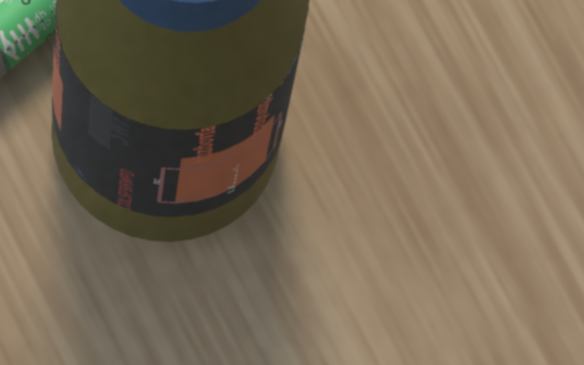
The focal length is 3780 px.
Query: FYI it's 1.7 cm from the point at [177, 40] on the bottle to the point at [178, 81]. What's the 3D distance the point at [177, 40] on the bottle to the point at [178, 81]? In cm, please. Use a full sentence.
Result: Taking depth into account, the point at [177, 40] on the bottle and the point at [178, 81] are 1.7 cm apart.
